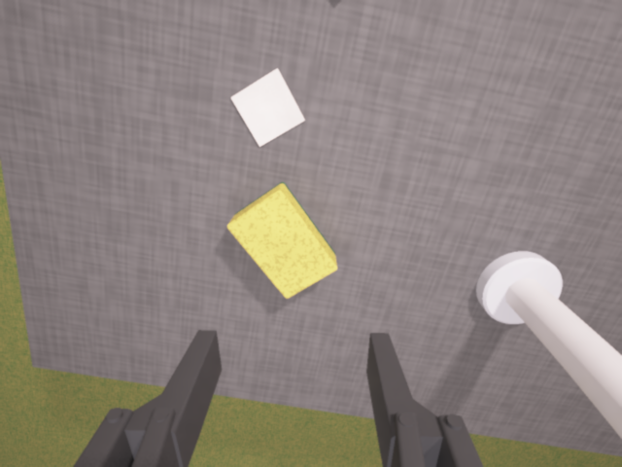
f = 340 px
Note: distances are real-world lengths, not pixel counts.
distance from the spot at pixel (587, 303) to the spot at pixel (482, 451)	161 centimeters
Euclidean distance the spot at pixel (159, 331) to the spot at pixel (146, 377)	9 centimeters
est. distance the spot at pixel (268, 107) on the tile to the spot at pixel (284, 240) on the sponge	13 centimeters
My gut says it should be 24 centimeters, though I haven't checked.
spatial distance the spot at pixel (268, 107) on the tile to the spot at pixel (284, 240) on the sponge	13 centimeters
